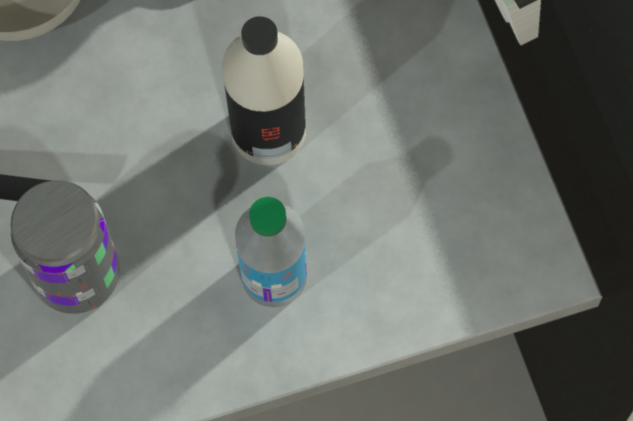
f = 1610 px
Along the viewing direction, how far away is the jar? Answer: 1.32 metres
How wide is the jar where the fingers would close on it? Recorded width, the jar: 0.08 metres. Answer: 0.08 metres
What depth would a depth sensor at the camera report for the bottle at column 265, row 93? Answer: 1.45 metres
